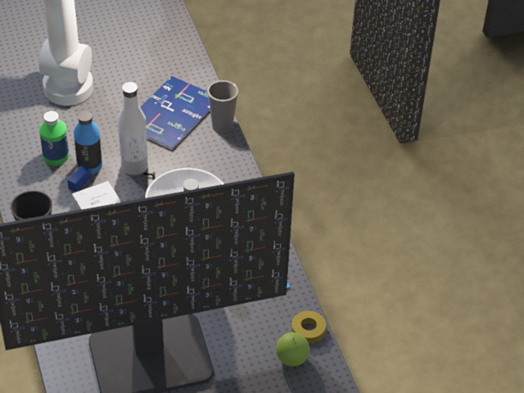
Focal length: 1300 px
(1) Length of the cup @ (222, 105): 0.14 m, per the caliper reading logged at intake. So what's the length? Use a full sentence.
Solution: The span of the cup @ (222, 105) along its longest direction is 0.14 m.
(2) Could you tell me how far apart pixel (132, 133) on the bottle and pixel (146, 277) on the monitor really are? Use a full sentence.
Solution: A string stretched from pixel (132, 133) on the bottle to pixel (146, 277) on the monitor would measure 0.61 m.
